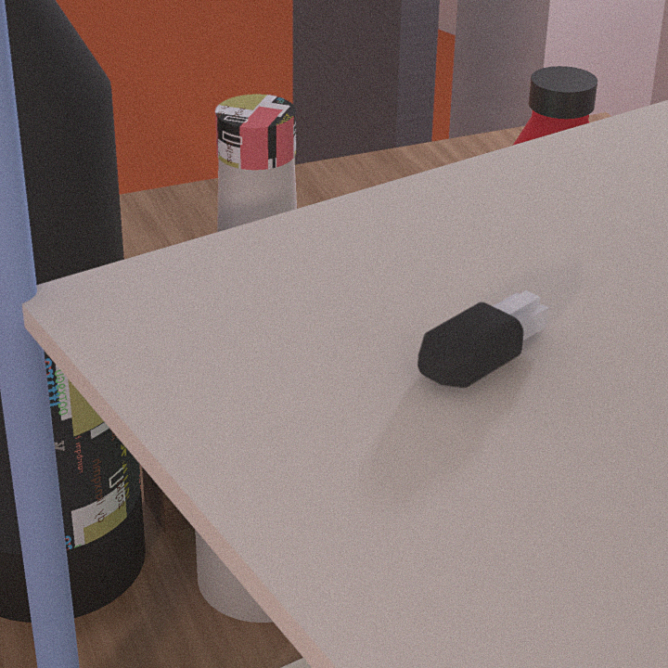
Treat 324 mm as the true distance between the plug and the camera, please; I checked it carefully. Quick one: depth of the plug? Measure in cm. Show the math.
Distance = 32.4 cm, as given
So the depth is 32.4 cm.
